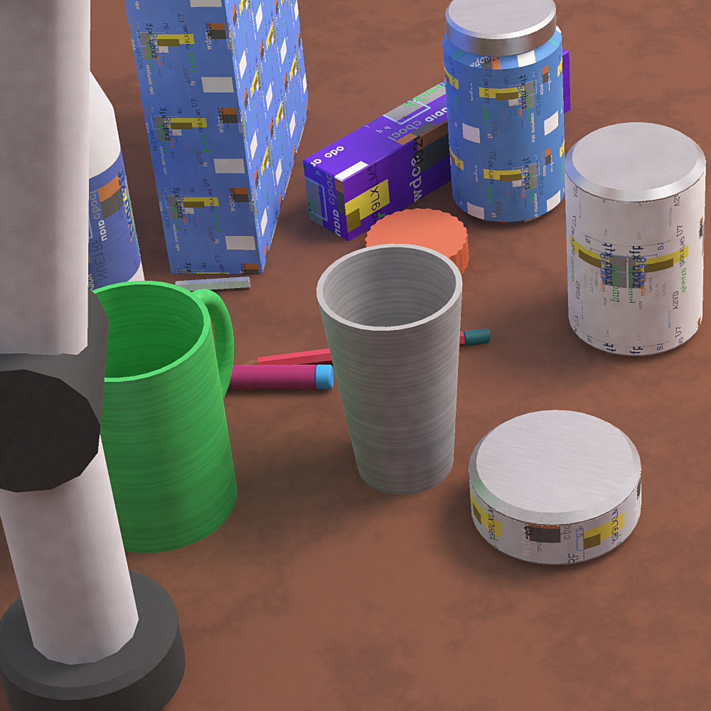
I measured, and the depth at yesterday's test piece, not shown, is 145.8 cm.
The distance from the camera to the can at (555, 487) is 101.9 cm.
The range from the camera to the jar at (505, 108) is 120.1 cm.
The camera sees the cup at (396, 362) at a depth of 101.2 cm.
